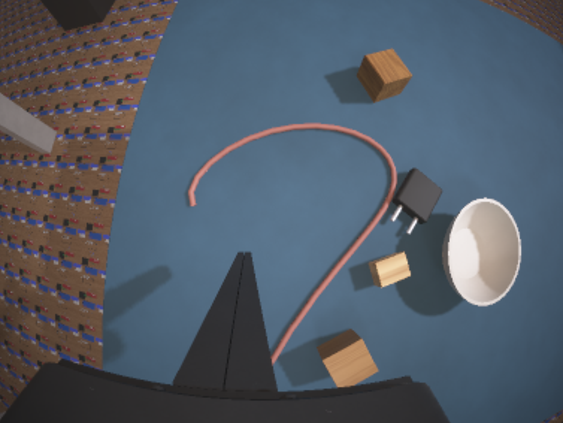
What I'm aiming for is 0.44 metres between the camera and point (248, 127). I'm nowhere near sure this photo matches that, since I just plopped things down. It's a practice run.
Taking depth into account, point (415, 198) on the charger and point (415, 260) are 0.057 metres apart.
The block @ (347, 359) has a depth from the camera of 0.189 metres.
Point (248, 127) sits 0.254 metres from the camera.
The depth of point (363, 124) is 0.256 metres.
